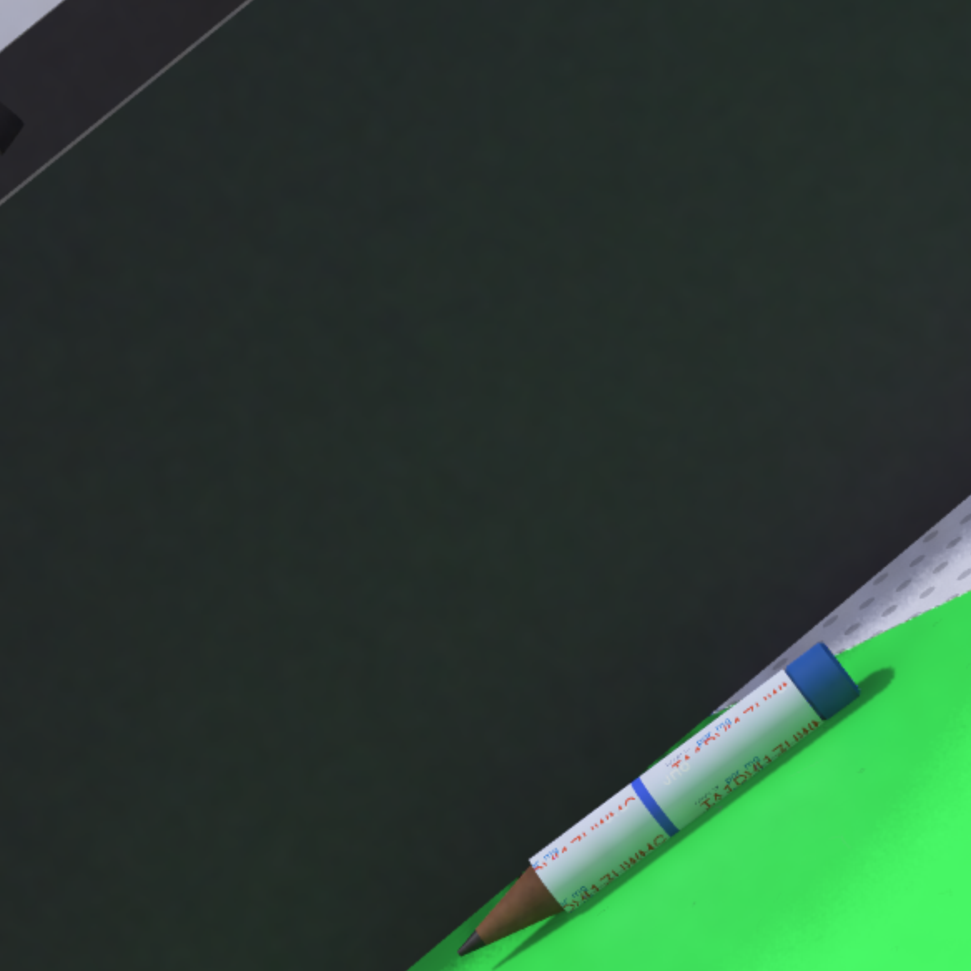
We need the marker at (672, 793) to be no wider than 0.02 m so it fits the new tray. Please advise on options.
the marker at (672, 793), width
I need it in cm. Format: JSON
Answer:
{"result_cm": 1.6}
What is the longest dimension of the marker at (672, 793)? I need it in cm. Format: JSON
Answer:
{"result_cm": 11.8}
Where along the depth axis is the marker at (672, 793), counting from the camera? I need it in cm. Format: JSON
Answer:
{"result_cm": 96.4}
